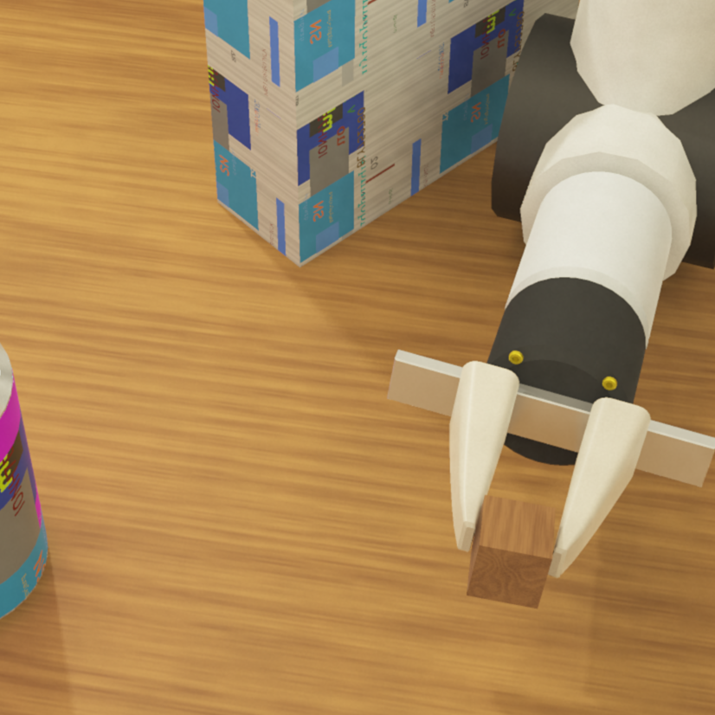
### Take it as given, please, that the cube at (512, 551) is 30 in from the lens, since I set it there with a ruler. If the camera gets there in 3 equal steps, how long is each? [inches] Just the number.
10

